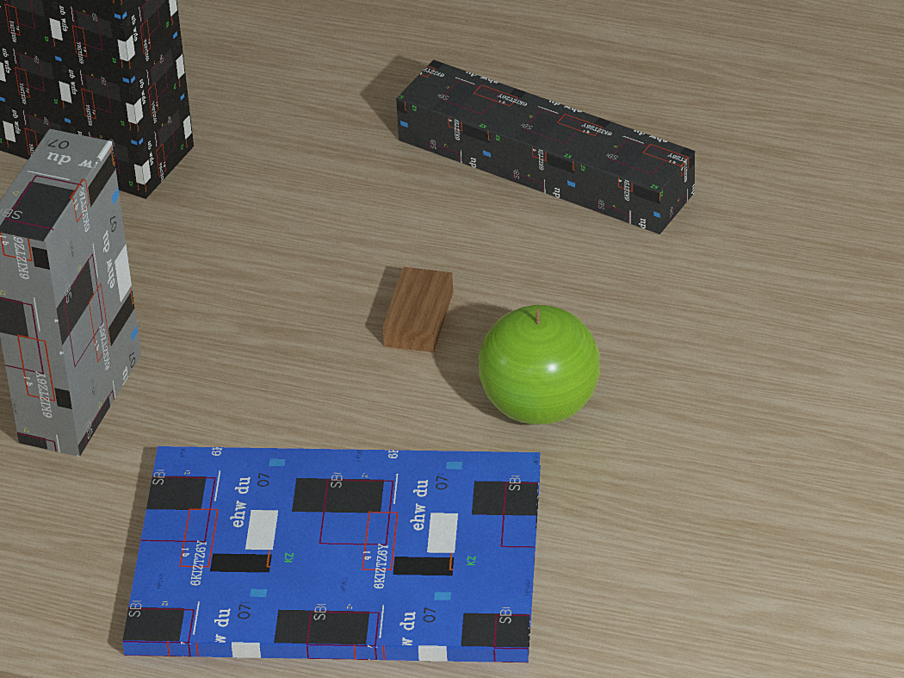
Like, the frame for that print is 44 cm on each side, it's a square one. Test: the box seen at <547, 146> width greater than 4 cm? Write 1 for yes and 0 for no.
1

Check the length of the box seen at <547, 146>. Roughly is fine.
around 20 cm

